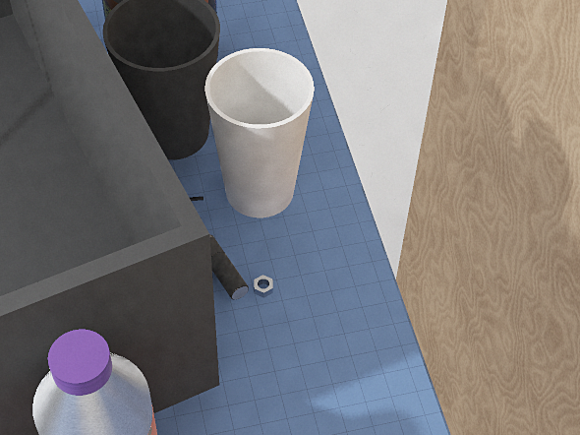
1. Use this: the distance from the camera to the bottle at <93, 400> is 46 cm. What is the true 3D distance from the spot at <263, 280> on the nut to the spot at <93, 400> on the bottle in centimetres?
19.8 cm
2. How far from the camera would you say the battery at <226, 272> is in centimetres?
63.4 cm
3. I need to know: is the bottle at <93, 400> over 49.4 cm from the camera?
nope
